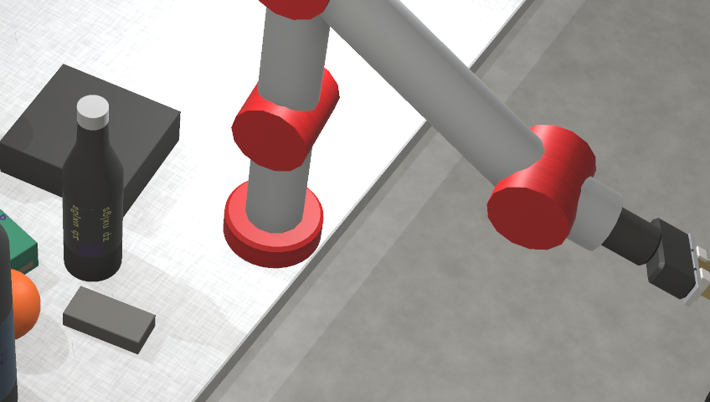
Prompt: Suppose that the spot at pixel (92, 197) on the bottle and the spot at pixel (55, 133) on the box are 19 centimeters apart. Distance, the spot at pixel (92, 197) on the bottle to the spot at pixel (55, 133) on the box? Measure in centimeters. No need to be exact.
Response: It comes to 19 centimeters.

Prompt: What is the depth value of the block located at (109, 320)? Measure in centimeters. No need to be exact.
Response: 181 centimeters from the camera.

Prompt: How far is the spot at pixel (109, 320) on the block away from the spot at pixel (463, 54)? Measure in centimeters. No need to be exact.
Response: It comes to 59 centimeters.

